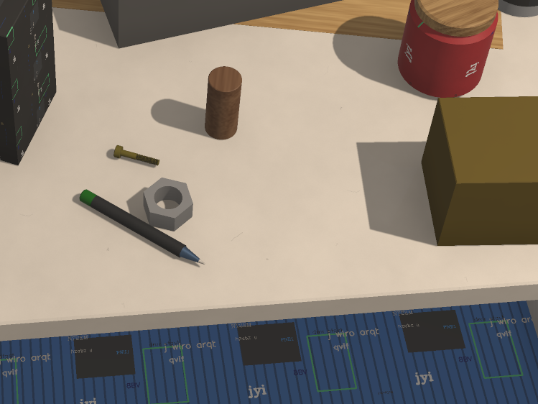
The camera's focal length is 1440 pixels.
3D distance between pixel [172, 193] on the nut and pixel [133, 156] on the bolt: 0.05 m
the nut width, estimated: 0.04 m
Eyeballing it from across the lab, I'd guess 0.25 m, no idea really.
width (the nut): 0.04 m
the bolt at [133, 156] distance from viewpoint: 1.29 m
